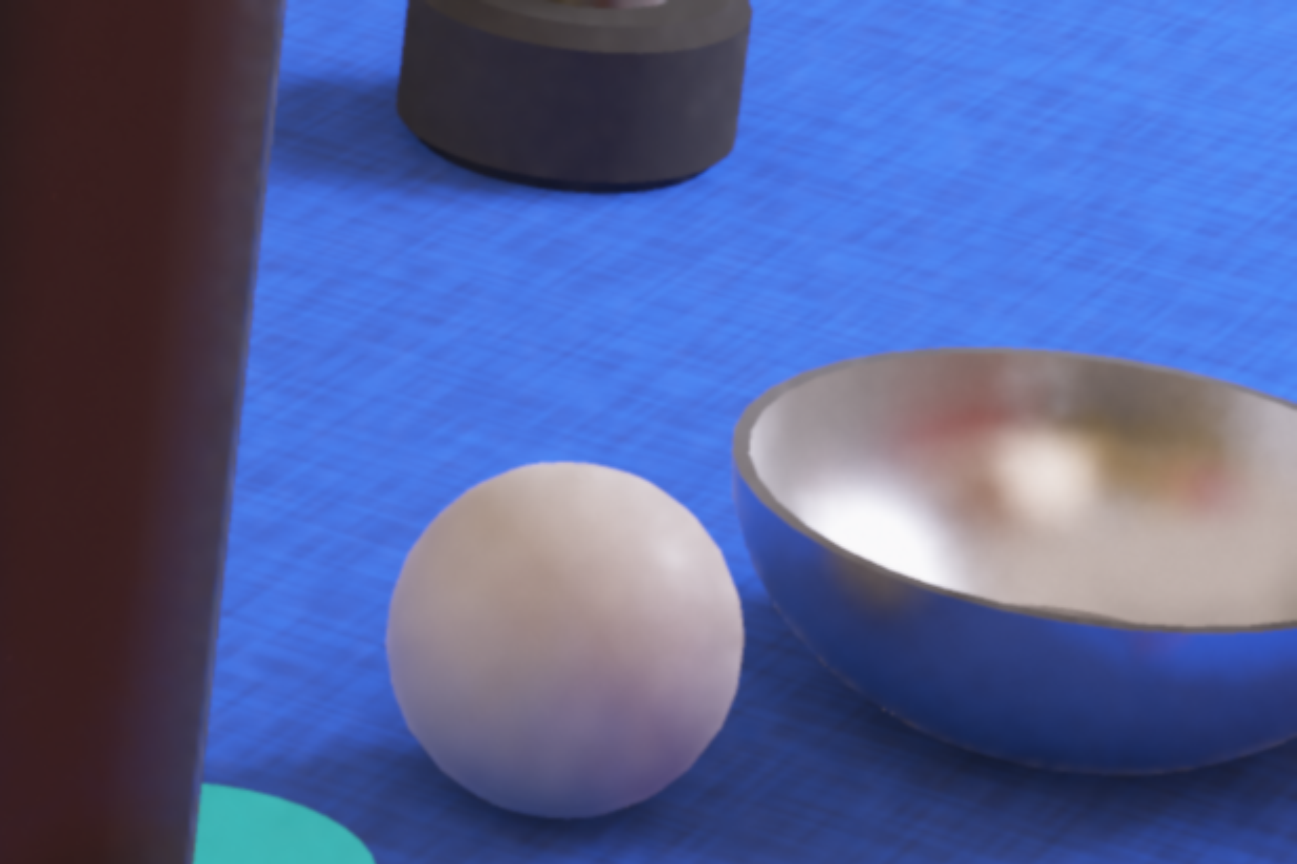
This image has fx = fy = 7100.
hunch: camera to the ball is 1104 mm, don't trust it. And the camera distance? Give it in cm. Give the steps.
Actual size ≈ 5.6 cm
Opposite edges: (422, 533), (705, 745)
Size in pixels = sqrt((705 - 422)^2 + (745 - 533)^2) = 354 px
Distance from the camera = focal length * actual size / size in pixels = 7100 * 5.6 / 354 = 112.3 cm
